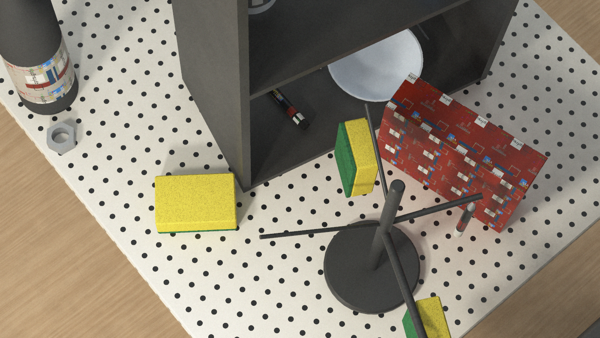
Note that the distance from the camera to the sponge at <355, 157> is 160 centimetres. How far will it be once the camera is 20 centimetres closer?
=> 140 centimetres.
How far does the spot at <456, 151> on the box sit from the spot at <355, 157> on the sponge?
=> 22 centimetres.
